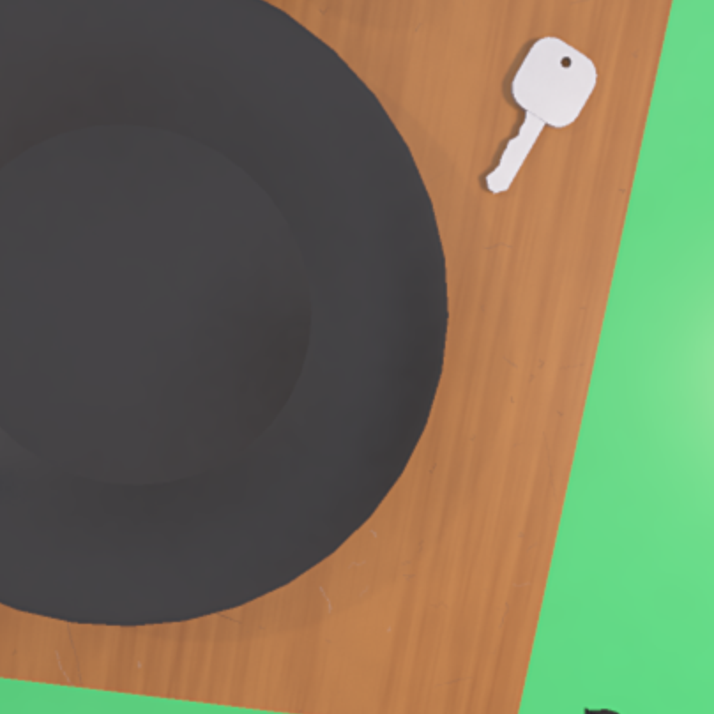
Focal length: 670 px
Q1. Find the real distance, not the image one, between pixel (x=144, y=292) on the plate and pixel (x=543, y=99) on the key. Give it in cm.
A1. approx 15.4 cm

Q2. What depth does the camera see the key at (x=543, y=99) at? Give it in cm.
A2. Somewhere near 23.4 cm.

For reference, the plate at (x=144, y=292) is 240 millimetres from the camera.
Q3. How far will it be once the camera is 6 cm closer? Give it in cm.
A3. That would be 18 cm.

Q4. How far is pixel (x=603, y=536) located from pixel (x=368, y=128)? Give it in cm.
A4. Straight line: 17.8 cm.

